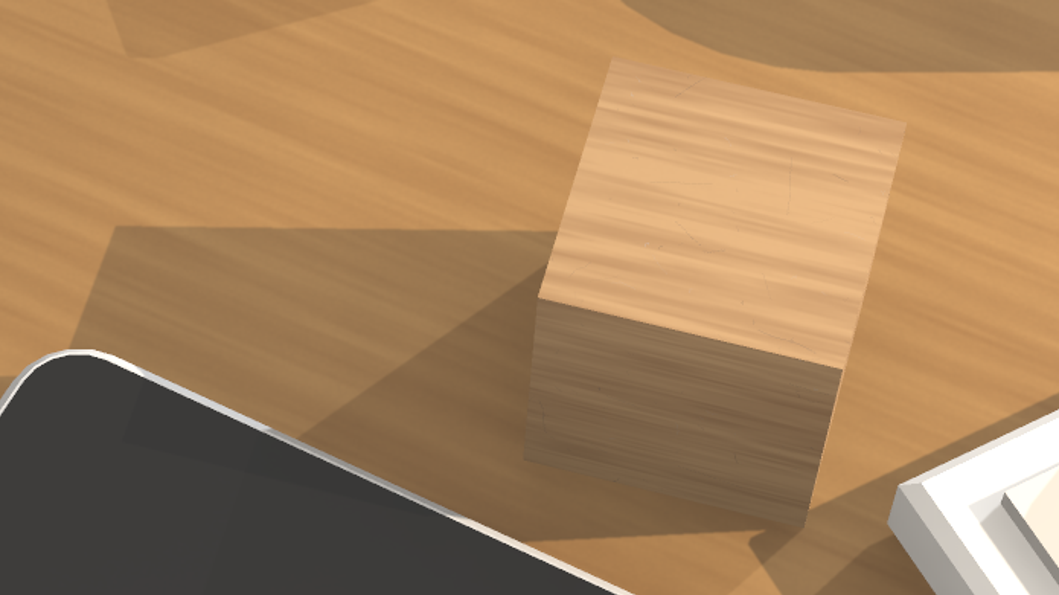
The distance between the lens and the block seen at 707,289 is 16.5 inches.
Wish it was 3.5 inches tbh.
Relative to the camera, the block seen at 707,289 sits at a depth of 16.5 inches.
